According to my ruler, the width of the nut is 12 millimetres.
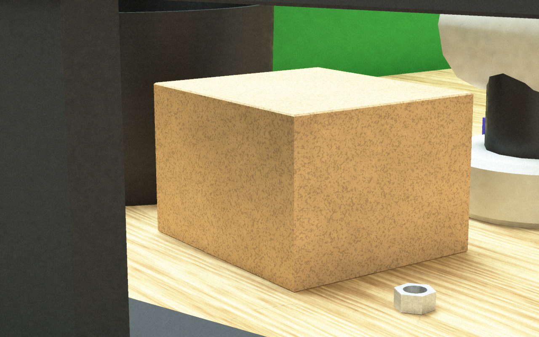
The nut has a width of 12 millimetres.
